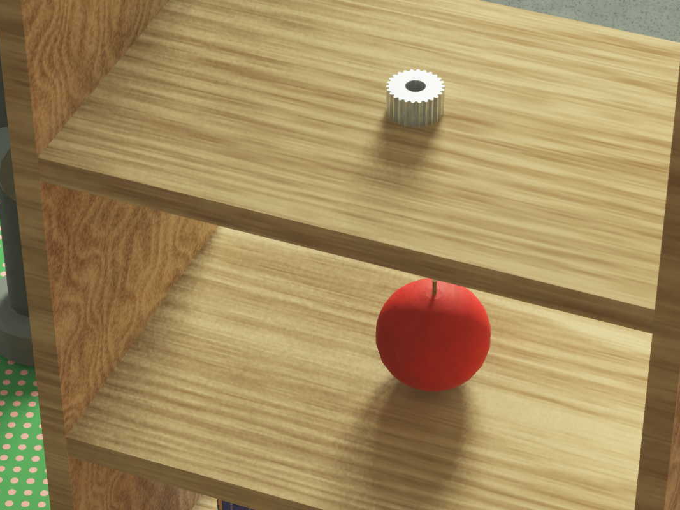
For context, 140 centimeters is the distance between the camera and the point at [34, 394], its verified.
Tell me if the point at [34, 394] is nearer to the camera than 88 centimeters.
No

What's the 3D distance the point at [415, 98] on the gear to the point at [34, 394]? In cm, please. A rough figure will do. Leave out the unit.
45

